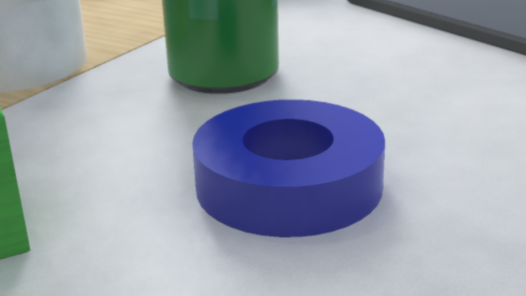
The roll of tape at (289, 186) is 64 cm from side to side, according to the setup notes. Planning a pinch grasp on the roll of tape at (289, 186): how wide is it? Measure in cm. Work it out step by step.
64 cm can't be right, so I'll go by the picture.
Depth ≈ 27.3 cm
Edges: (194, 168), (383, 168)
Span in the image = 383 - 194 = 189 px
Focal length ≈ 810 px
Actual span = depth × span in the image / focal length = 27.3 × 189 / 810 = 6.4 cm
